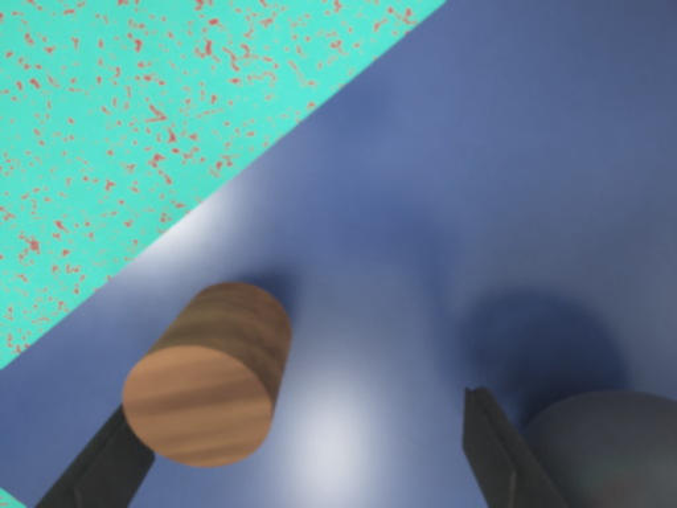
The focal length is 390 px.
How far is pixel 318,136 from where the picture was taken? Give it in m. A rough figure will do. 0.1 metres
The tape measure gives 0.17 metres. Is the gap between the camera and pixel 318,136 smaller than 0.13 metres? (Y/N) N
